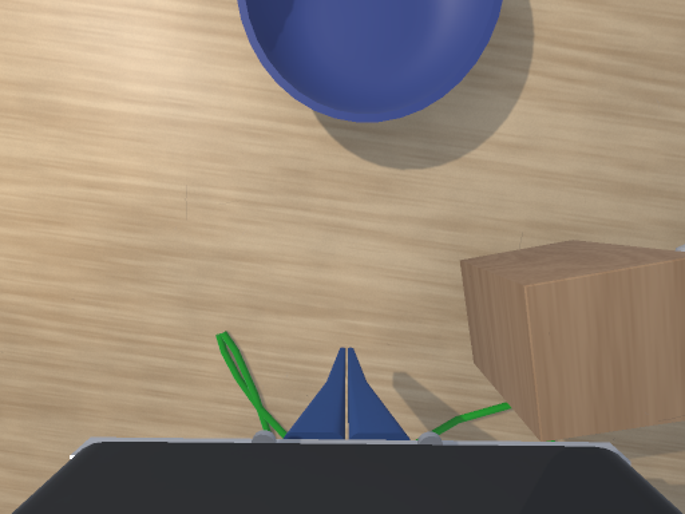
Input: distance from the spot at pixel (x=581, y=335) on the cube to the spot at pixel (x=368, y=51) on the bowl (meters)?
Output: 0.13
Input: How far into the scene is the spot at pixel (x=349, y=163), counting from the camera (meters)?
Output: 0.133
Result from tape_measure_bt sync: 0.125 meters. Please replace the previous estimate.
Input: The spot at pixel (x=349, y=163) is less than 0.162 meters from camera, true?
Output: Yep
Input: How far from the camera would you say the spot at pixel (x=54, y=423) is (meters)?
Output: 0.145
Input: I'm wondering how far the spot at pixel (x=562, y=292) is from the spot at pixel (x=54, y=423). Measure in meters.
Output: 0.225
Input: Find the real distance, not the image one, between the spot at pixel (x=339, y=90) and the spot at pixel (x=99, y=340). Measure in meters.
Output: 0.156
